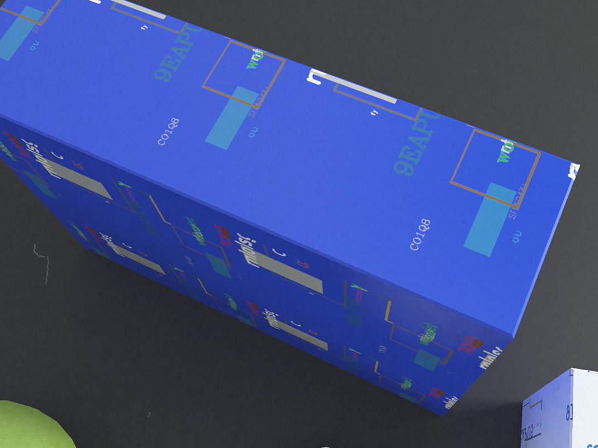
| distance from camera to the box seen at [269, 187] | 217 mm |
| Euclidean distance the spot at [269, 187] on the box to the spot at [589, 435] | 147 mm |
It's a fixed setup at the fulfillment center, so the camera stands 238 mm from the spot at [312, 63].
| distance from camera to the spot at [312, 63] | 238 mm |
